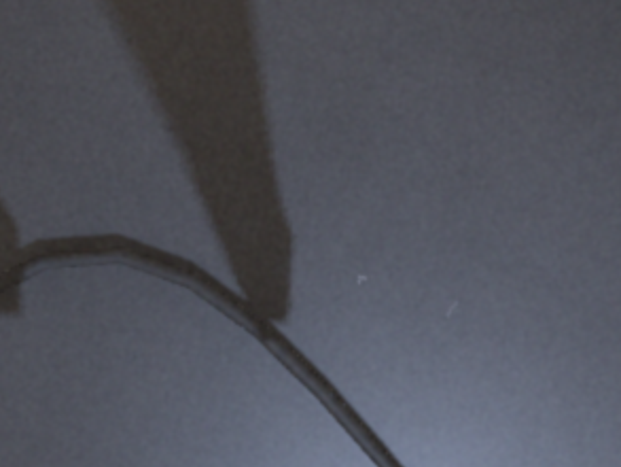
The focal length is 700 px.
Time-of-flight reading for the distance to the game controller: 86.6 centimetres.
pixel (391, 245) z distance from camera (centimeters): 14.3
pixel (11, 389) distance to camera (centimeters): 13.8
